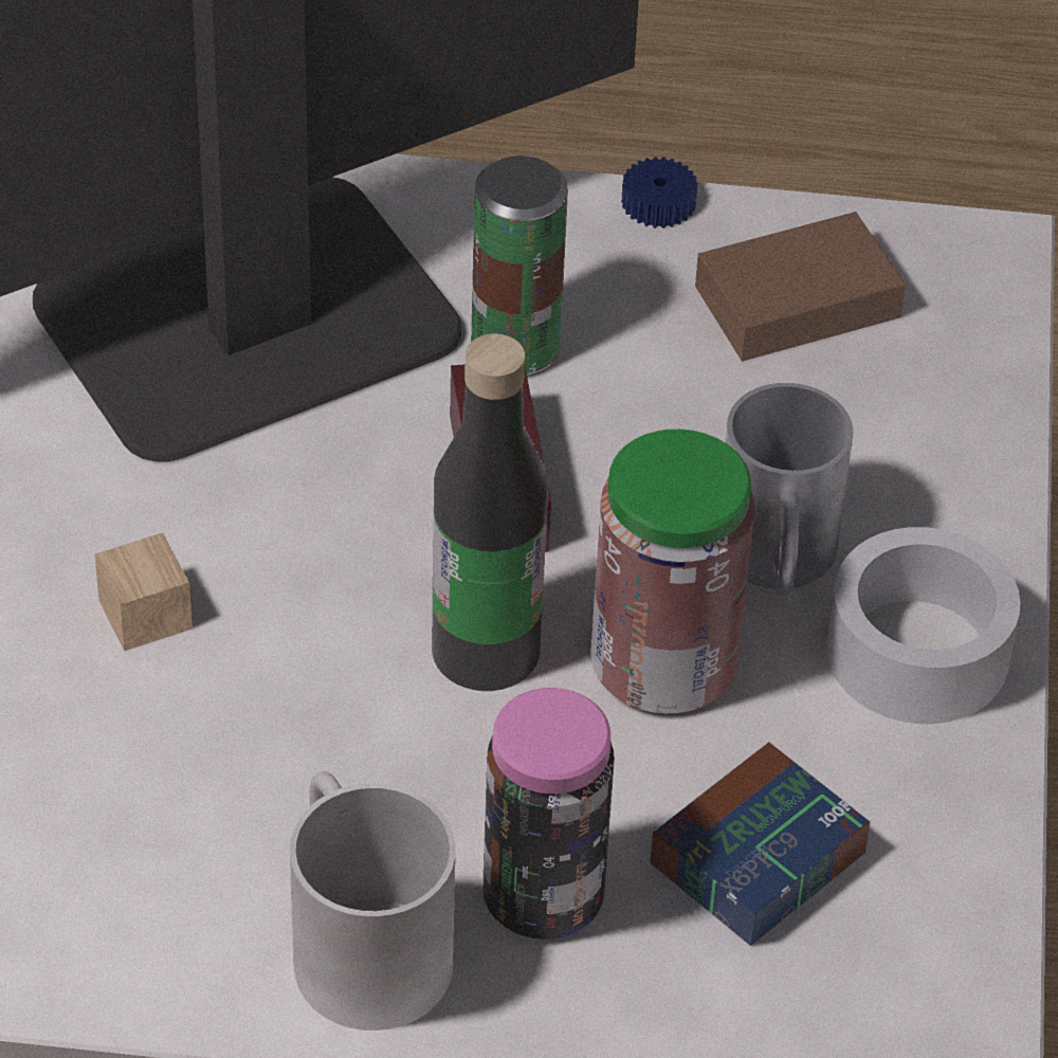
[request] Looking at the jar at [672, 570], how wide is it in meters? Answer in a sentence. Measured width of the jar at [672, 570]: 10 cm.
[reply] No need to estimate: it's 0.1 m.
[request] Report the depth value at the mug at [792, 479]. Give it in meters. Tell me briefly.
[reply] 2.5 m from the camera.
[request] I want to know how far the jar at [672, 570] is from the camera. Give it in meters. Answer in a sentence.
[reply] It's 2.38 m away.
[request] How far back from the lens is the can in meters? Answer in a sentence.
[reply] It's 2.62 m away.
